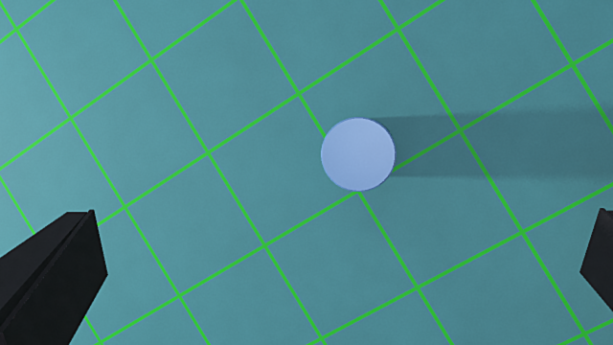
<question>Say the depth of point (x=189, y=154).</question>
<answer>Maybe 215 mm.</answer>
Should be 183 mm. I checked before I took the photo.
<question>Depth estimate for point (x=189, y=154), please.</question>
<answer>That's 183 mm.</answer>
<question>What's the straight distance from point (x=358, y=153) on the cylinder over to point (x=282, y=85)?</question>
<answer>It comes to 55 mm.</answer>
